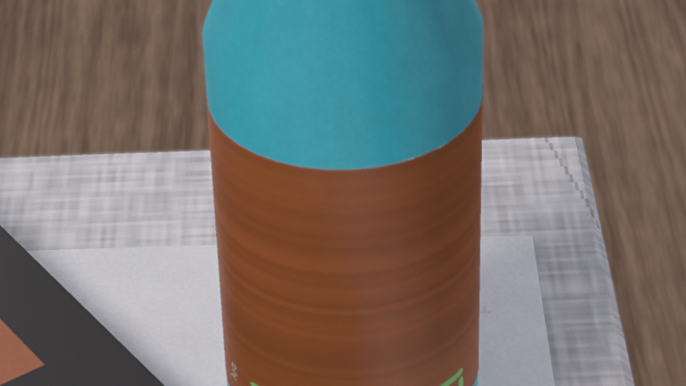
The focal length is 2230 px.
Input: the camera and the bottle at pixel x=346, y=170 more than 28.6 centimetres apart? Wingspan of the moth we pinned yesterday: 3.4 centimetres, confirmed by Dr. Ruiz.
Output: yes
